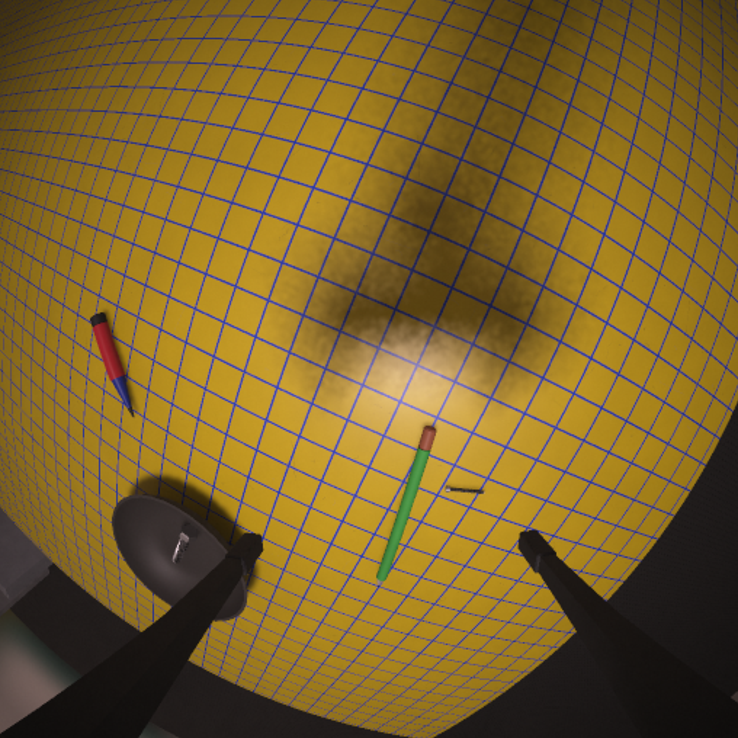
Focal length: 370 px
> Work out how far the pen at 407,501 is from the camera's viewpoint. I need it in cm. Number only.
23.9
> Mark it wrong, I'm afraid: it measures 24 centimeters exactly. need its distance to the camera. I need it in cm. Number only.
24
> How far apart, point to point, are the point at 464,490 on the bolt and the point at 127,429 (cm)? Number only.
28.5
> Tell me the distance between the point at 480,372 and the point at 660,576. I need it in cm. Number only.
152.8
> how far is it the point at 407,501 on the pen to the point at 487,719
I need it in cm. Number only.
215.3
